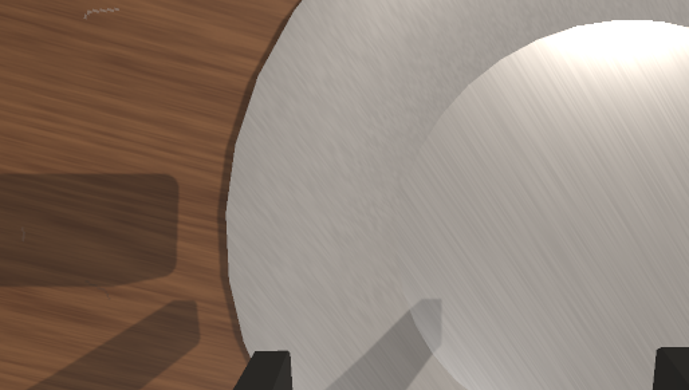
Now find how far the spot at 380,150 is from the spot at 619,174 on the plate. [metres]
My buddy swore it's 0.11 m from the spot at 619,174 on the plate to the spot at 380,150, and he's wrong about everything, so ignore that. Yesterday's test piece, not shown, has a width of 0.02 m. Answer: 0.08 m
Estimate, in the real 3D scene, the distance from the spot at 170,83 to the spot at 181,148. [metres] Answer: 0.021 m
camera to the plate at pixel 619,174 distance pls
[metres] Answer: 0.195 m
